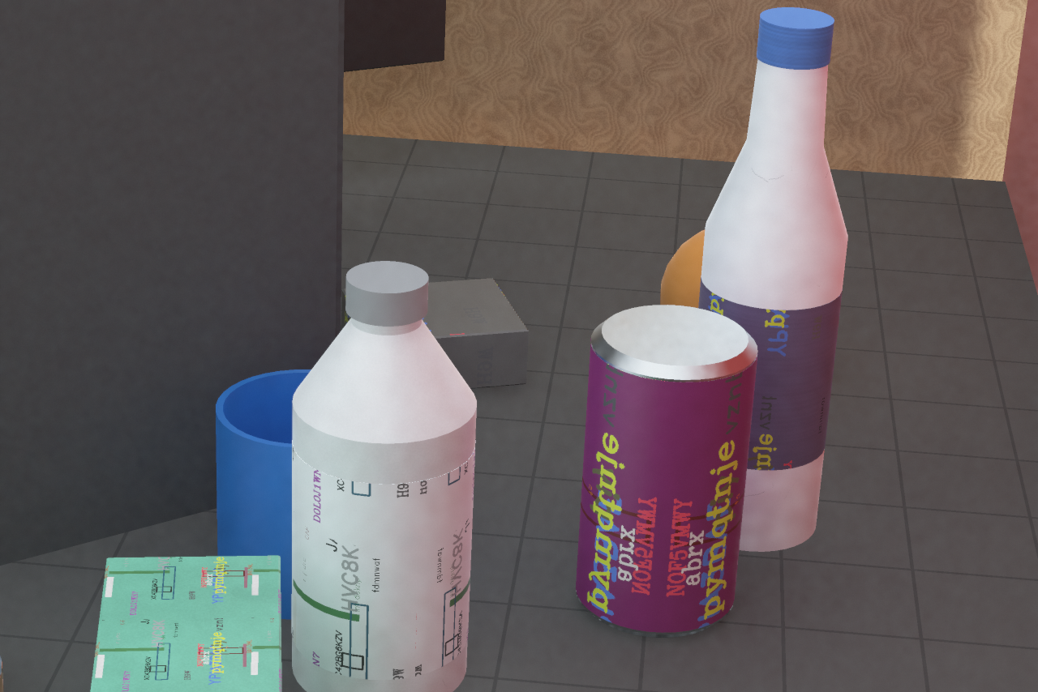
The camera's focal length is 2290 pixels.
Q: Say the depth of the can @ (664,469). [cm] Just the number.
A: 89.2
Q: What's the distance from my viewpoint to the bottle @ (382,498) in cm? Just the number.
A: 83.2
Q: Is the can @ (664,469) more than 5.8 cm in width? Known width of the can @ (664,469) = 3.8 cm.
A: no
